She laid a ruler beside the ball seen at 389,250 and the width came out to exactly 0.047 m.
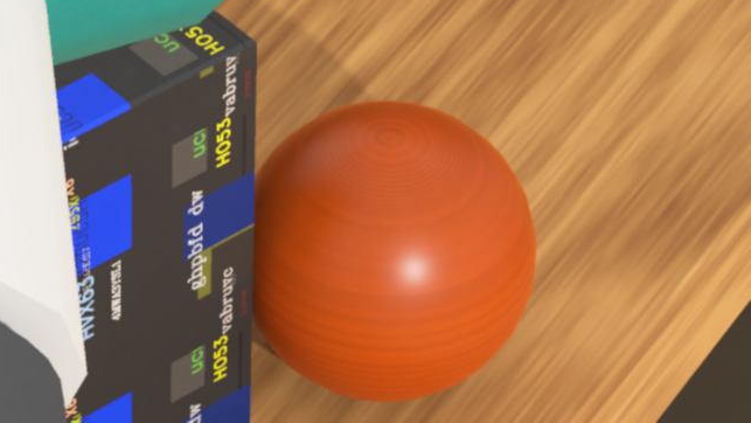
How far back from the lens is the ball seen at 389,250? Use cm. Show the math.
True size: about 4.7 cm (given)
Opposite edges: (254, 248), (536, 254)
Size in the image = sqrt((536 - 254)^2 + (254 - 248)^2) = 282 px
Focal length: about 5130 px
Distance from the camera = focal length * true size / size in the image = 5130 * 4.7 / 282 = 85.5 cm
